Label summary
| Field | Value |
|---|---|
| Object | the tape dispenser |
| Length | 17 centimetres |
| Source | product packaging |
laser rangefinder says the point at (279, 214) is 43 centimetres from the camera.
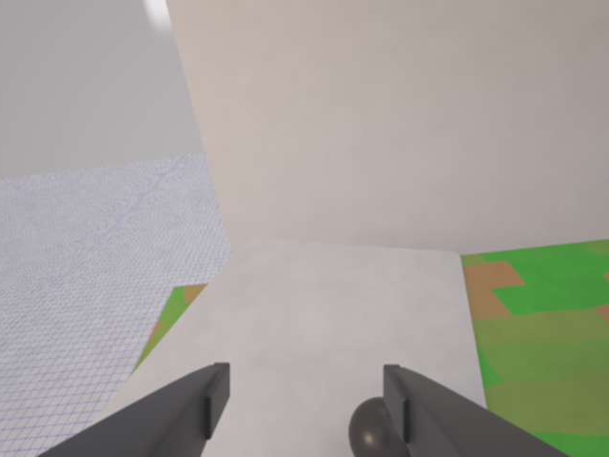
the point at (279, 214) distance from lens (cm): 43
